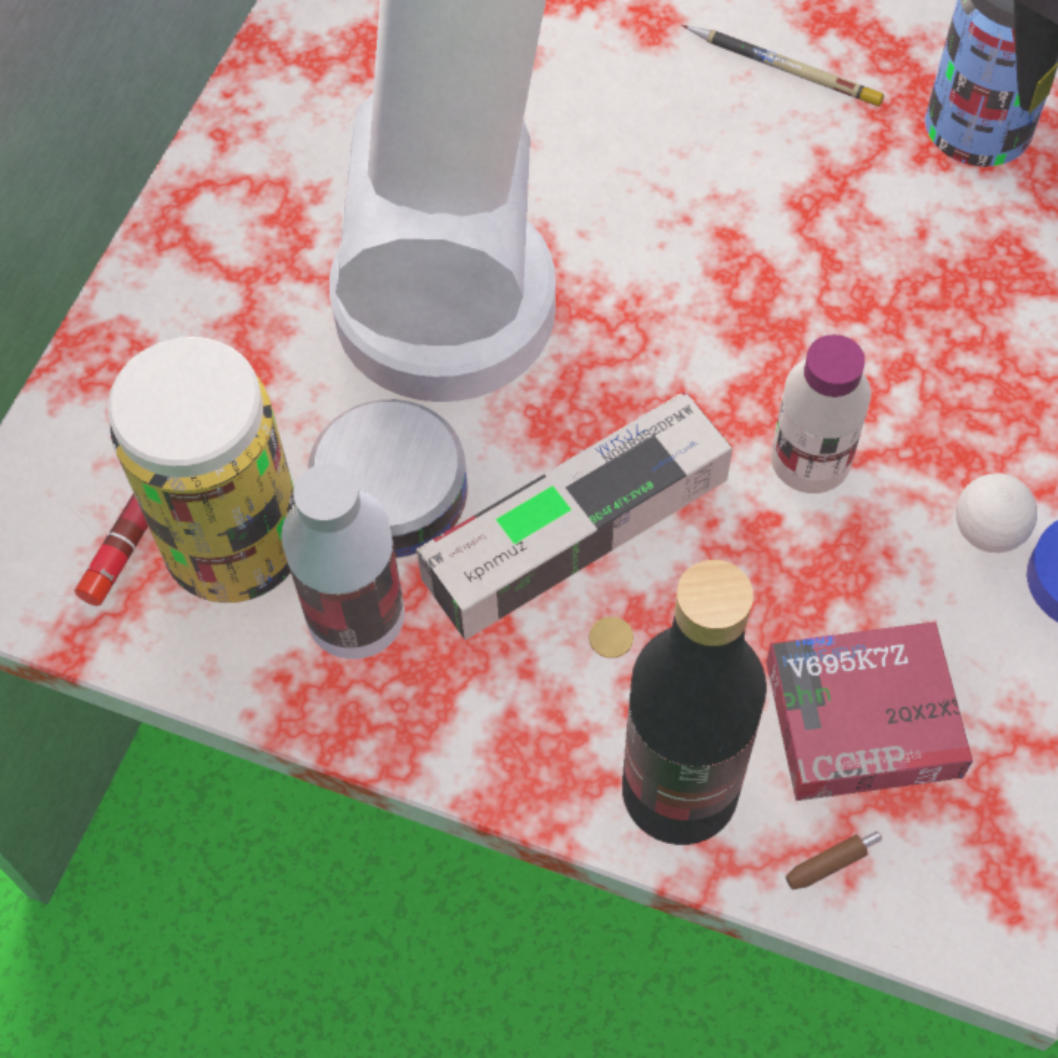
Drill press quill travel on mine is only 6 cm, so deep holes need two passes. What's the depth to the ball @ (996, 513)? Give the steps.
Actual size ≈ 4.1 cm
Endpoints: (956, 513), (1036, 513)
Size in pixels = 1036 - 956 = 80 px
Focal length ≈ 1770 px
Distance = focal length × actual size / size in pixels = 1770 × 4.1 / 80 = 90.7 cm
